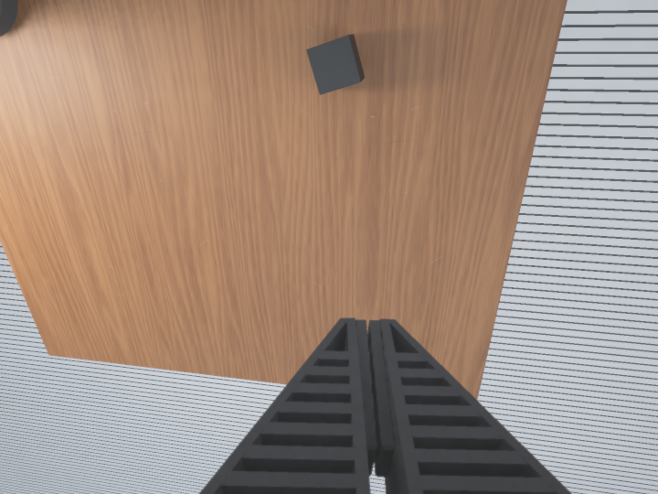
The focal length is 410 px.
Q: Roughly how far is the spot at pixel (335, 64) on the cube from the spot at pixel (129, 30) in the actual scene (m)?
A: approx 0.194 meters
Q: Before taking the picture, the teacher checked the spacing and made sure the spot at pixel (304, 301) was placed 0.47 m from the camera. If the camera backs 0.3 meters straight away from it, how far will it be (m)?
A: Going by the figure you gave, it's 0.77 meters.
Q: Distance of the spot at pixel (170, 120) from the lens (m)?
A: 0.396 meters.
